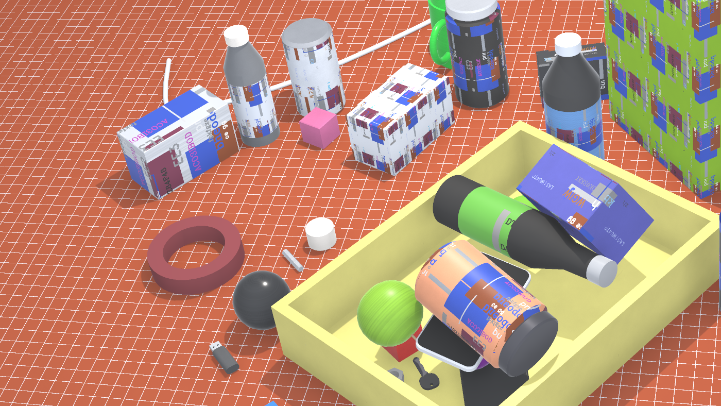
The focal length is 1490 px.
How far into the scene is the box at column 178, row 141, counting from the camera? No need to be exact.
187 cm
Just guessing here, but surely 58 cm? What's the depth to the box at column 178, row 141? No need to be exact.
187 cm
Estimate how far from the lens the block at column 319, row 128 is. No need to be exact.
190 cm
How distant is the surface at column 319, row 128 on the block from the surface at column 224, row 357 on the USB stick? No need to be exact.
38 cm
